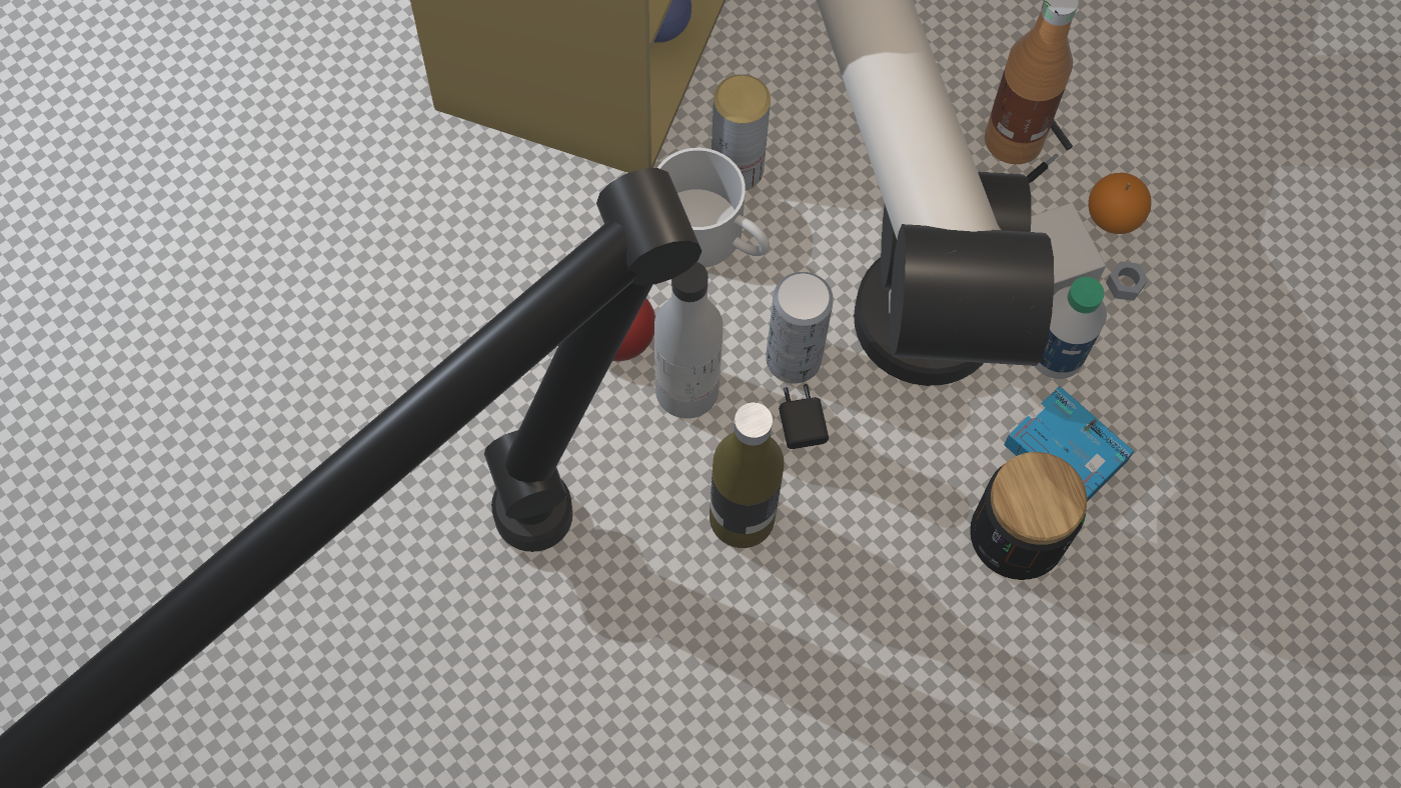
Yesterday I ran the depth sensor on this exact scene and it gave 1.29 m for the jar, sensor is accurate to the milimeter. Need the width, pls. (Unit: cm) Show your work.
Distance from the camera = 129.0 cm (as stated)
Edges: (984, 493), (1074, 538)
Size in pixels = sqrt((1074 - 984)**2 + (538 - 493)**2) = 101 px
Focal length ~ 1750 px
True size = distance from the camera * size in pixels / focal length = 129.0 * 101 / 1750 = 7.4 cm
